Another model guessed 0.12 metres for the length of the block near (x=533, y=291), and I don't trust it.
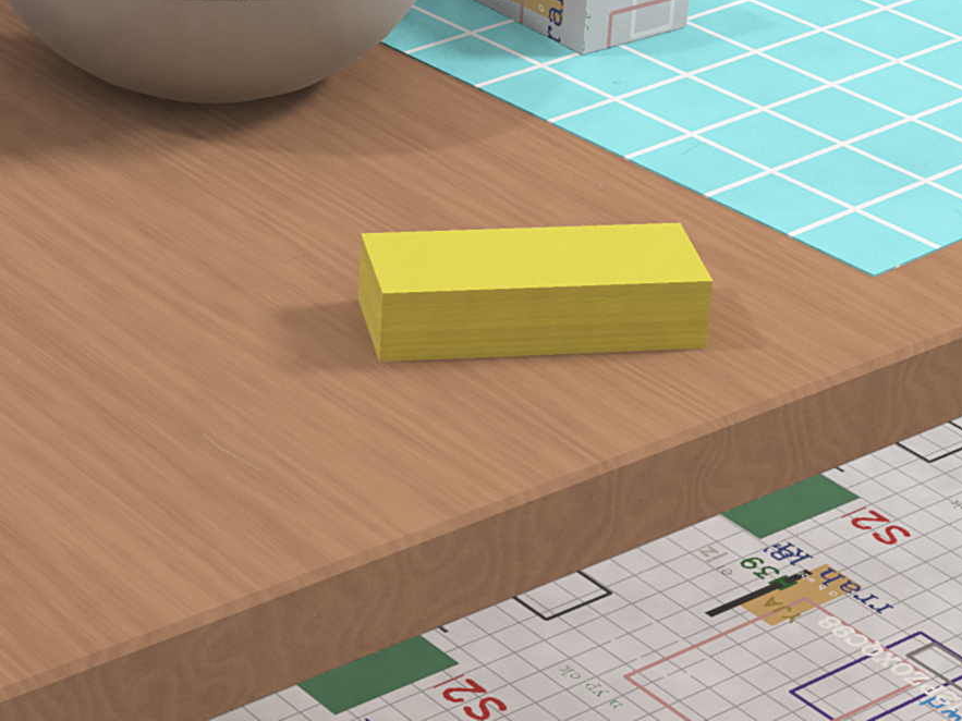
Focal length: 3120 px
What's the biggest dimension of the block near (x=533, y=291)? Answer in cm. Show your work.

Distance from the camera ≈ 80.1 cm
Edge pixels: (358, 298), (711, 285)
Apparent size = √((711 − 358)² + (298 − 285)²) = 353 px
True size = distance from the camera × apparent size ÷ focal length = 80.1 × 353 ÷ 3120 = 9.1 cm
